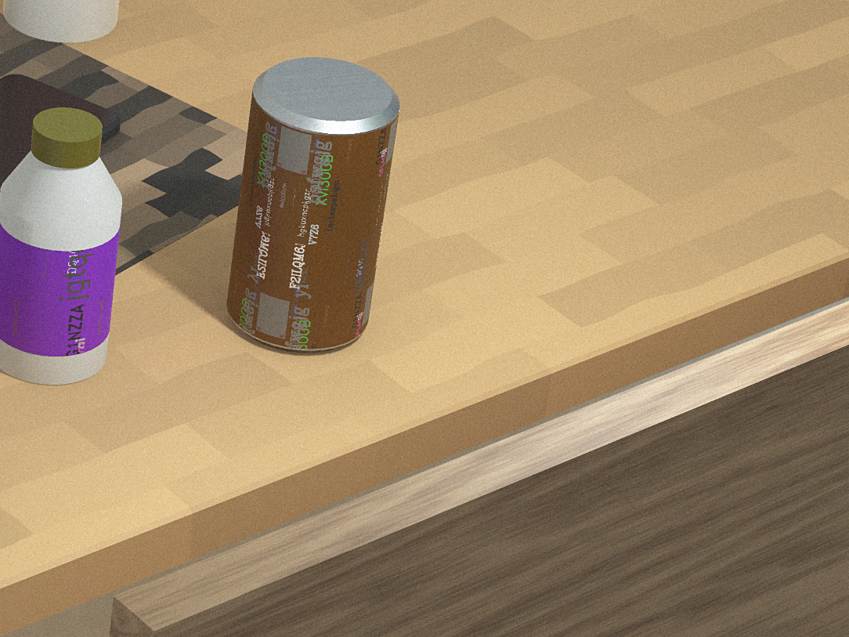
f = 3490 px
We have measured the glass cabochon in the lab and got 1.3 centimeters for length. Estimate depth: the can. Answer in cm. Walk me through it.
Actual size ≈ 13.4 cm
Endpoints: (290, 351), (331, 59)
Apparent size = √((331 - 290)² + (351 - 59)²) = 295 px
Depth = focal length · actual size / apparent size = 3490 · 13.4 / 295 = 158.5 cm
